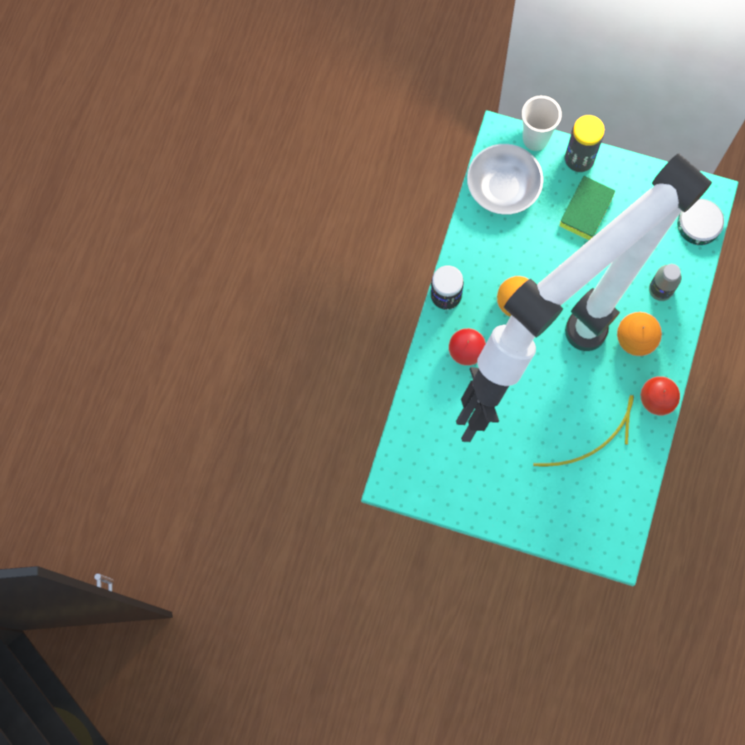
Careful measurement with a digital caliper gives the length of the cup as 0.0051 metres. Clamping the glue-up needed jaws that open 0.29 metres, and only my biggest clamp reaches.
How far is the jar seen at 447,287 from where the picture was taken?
2.3 metres.

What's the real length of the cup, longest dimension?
0.0051 metres can't be right. It looks like about 0.1 metres.

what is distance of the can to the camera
2.4 metres.

